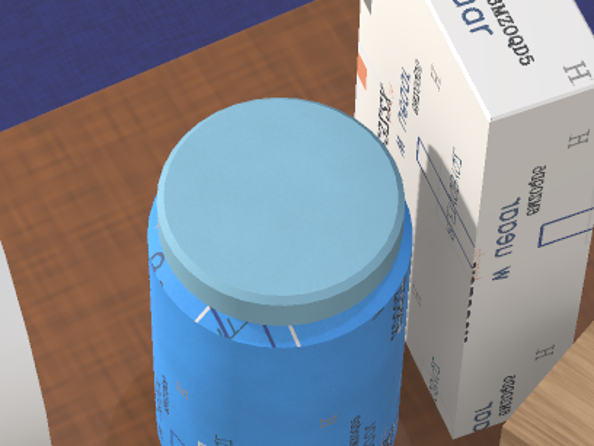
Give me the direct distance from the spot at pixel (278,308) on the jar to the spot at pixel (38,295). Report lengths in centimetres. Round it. 17
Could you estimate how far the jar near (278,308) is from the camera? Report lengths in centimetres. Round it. 88
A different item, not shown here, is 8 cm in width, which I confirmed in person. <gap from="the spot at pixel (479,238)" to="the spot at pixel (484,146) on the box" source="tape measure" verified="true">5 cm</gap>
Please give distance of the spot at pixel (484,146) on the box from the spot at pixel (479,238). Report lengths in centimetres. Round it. 5
